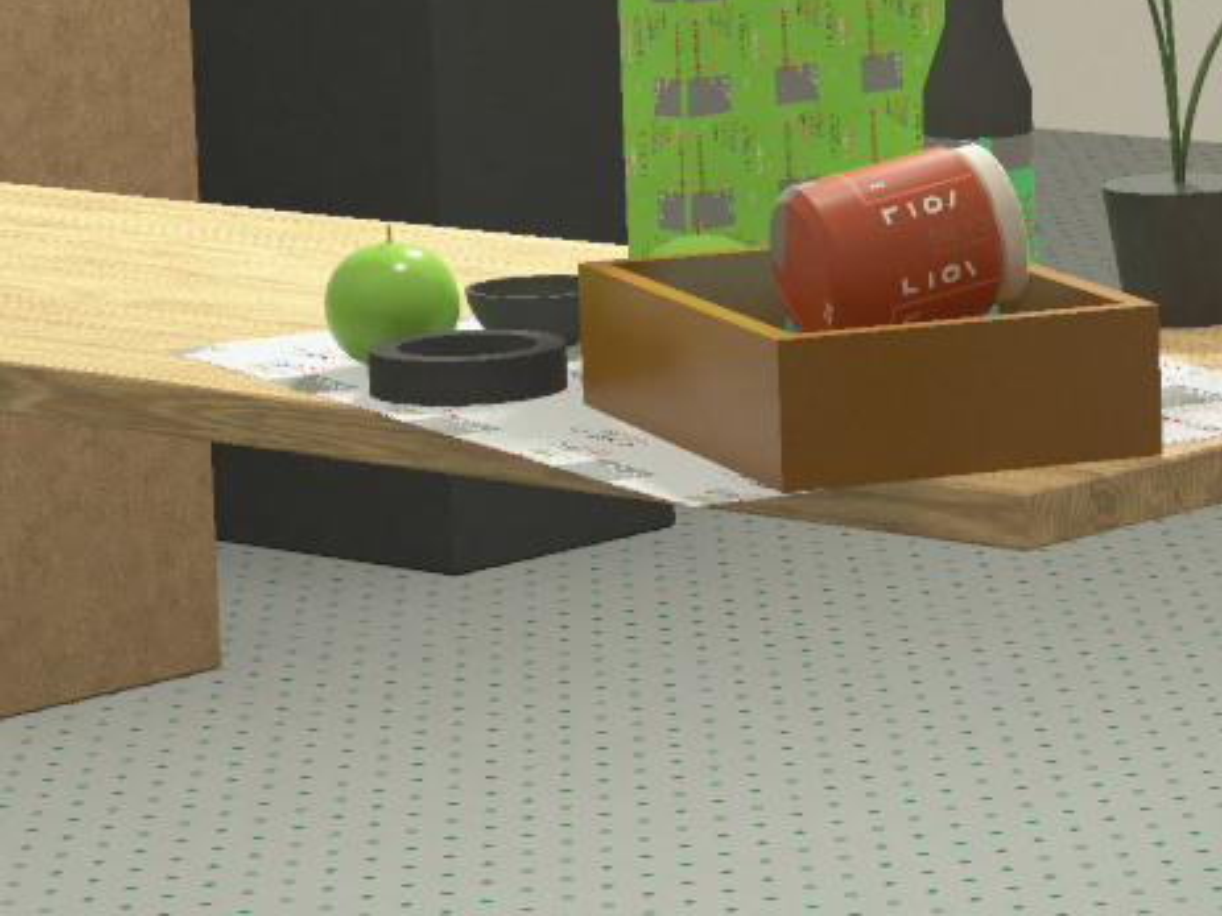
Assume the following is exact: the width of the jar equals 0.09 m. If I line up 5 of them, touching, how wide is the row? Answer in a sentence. It works out to 0.45 m.
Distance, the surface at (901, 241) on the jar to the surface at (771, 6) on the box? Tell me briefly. Straight line: 0.47 m.
